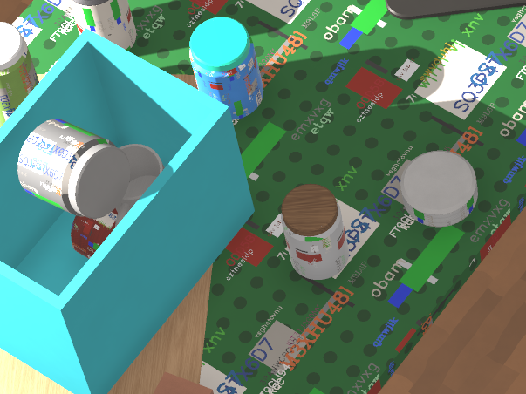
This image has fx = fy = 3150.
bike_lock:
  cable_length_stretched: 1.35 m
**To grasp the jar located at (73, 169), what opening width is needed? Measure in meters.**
approximately 0.09 m

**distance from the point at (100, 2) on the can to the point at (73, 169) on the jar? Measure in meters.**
approximately 0.34 m

